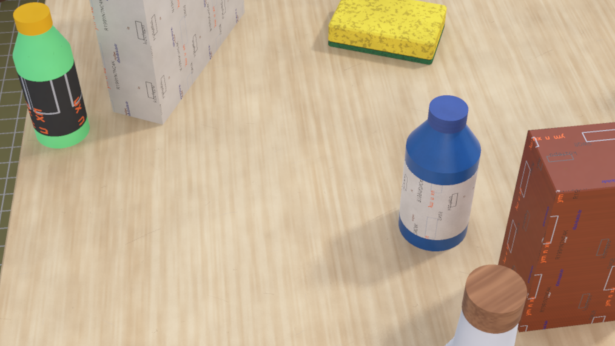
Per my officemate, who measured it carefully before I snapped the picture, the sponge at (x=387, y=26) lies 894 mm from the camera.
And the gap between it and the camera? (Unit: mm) 894 mm
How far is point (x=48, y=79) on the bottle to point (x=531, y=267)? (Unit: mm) About 419 mm
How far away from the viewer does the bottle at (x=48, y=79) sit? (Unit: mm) About 757 mm
